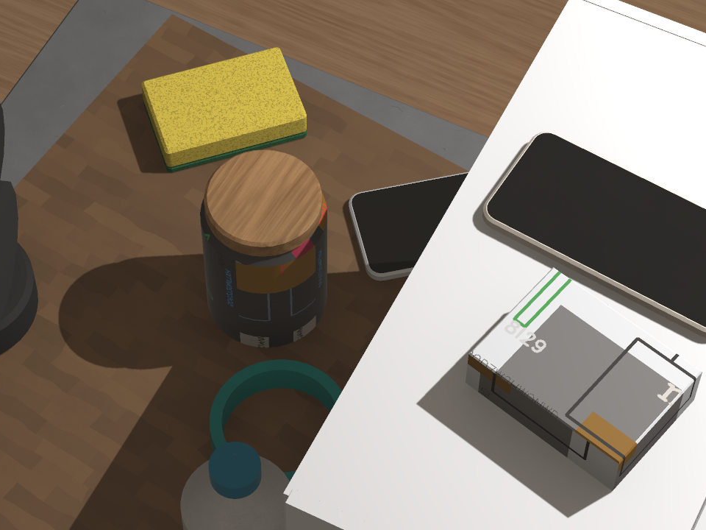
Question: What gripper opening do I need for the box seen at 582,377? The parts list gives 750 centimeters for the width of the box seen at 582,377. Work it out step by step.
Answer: 750 centimeters can't be right, so I'll go by the picture.
Distance from the camera ≈ 106.5 cm
Edges: (503, 318), (662, 435)
Size in the image = √((662 - 503)² + (435 - 318)²) = 197 px
Focal length ≈ 2120 px
True size = distance from the camera · size in the image / focal length = 106.5 · 197 / 2120 = 9.9 cm
